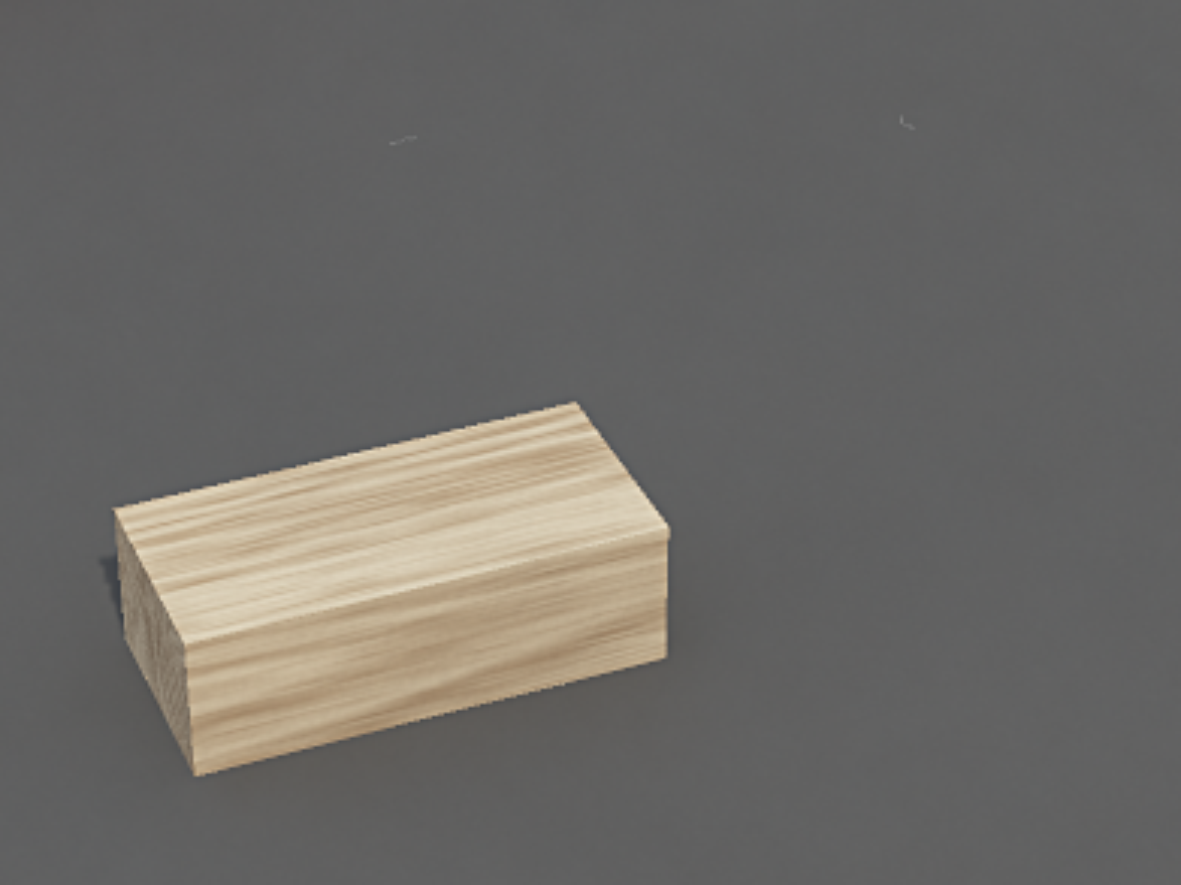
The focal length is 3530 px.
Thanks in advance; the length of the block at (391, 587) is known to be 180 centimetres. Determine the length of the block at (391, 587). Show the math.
180 centimetres can't be right, so I'll go by the picture.
Distance from the camera ≈ 35.4 cm
Opposite edges: (131, 648), (666, 523)
Apparent size = sqrt((666 - 131)^2 + (648 - 523)^2) = 549 px
Actual size = distance from the camera * apparent size / focal length = 35.4 * 549 / 3530 = 5.5 cm
